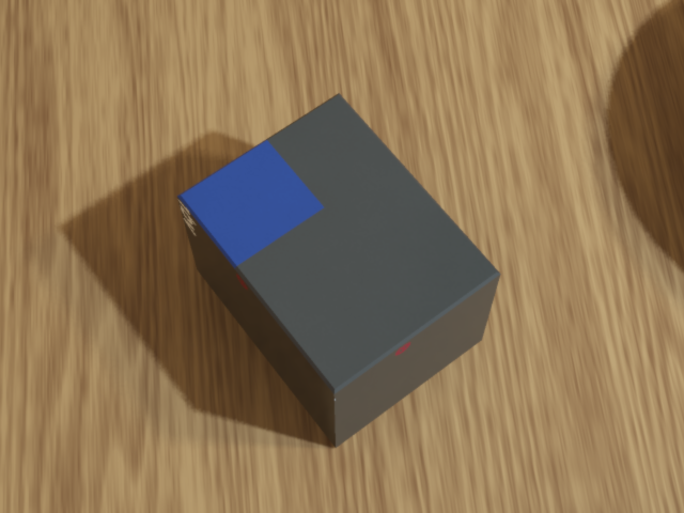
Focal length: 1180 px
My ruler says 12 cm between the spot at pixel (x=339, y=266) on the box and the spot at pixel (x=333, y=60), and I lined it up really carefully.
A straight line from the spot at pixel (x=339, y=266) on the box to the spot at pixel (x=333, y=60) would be 12 cm long.
